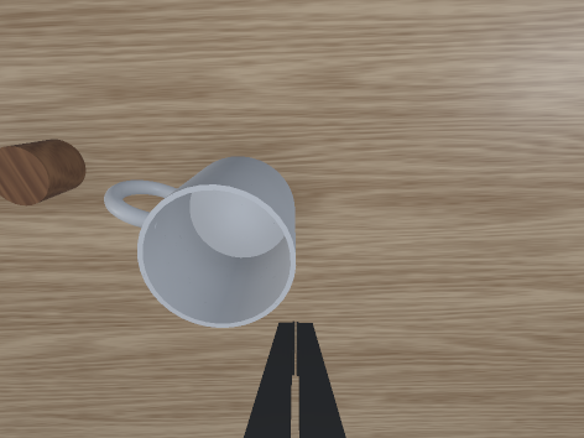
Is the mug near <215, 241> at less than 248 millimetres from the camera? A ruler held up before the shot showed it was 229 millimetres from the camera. yes
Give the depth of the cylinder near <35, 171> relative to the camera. 181 millimetres
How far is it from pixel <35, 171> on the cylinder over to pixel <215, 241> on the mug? 108 millimetres
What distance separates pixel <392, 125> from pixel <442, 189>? 55 millimetres
